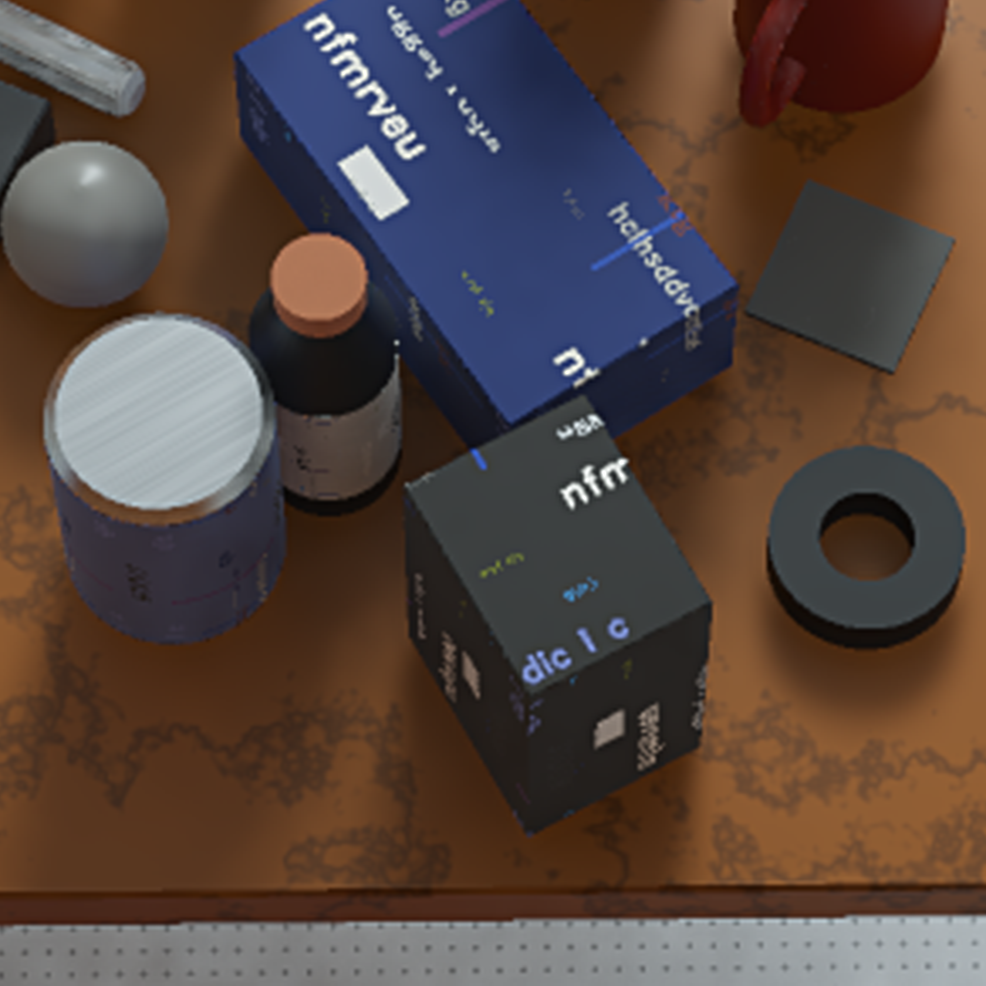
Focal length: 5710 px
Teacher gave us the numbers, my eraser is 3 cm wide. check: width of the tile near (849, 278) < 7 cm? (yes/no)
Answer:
Yes.
